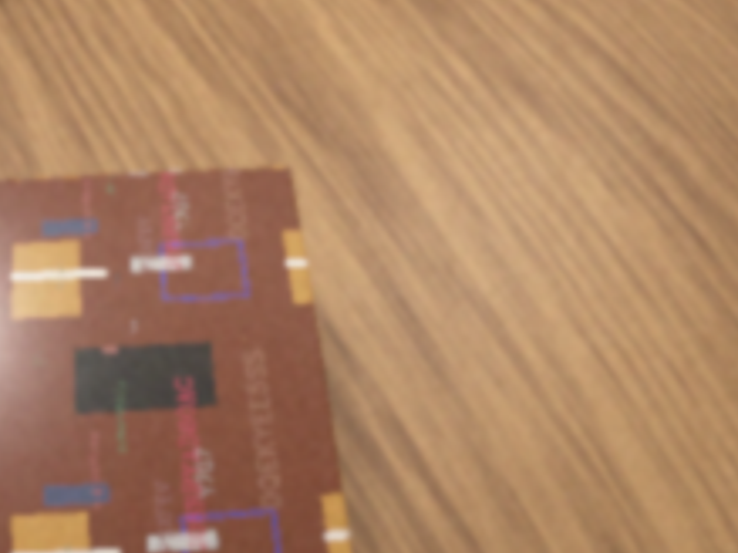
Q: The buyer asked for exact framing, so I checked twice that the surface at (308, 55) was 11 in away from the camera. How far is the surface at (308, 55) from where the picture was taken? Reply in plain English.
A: The surface at (308, 55) has a depth from the camera of 11 in.
